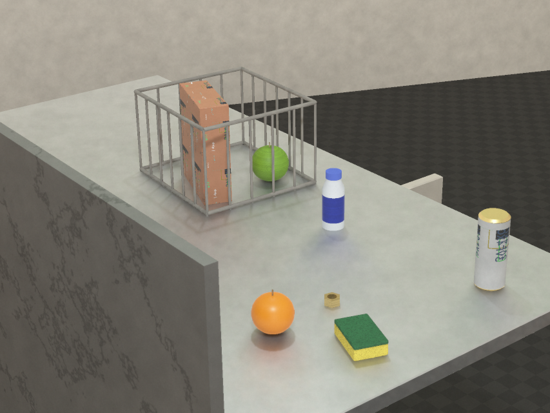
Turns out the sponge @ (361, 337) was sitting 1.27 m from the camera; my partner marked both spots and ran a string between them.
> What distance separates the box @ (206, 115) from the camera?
1.6 m from the camera.
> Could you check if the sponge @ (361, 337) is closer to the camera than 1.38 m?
Yes.
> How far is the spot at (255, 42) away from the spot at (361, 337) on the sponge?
Straight line: 2.75 m.
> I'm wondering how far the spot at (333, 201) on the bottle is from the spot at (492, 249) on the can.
Straight line: 0.27 m.
